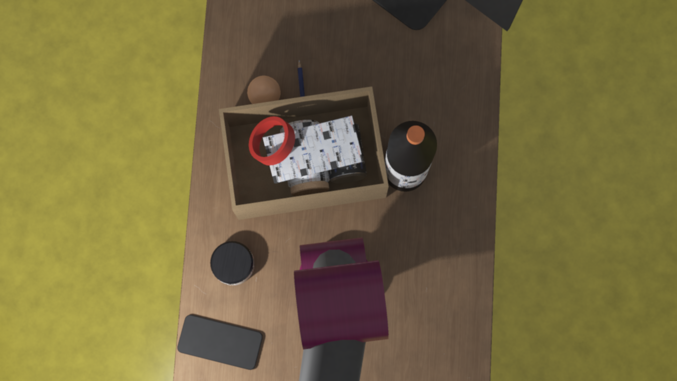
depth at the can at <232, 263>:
2.03 m
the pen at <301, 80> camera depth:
2.12 m
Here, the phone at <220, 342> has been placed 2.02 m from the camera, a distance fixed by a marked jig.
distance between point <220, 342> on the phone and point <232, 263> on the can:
0.16 m
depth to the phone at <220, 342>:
2.02 m
